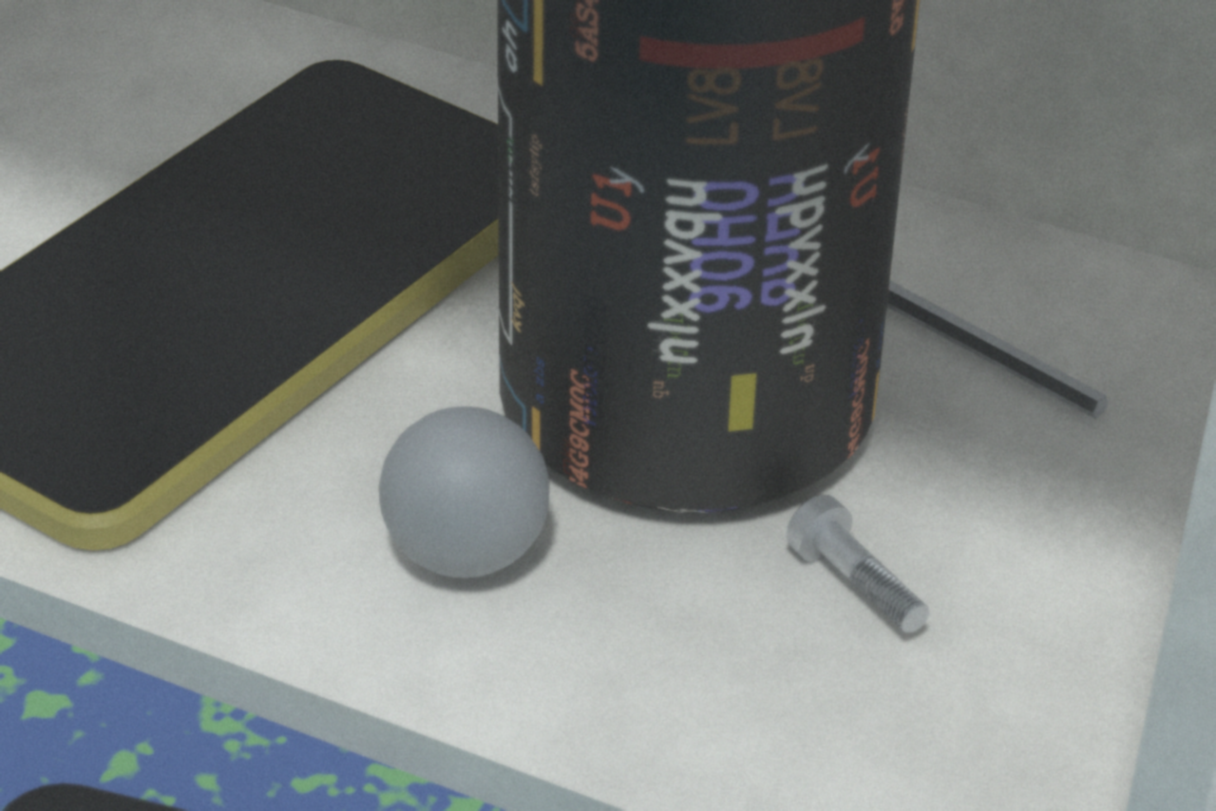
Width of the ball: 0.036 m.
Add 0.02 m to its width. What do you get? 0.056 m
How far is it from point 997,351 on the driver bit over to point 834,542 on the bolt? roughly 0.086 m
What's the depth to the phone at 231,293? roughly 0.659 m
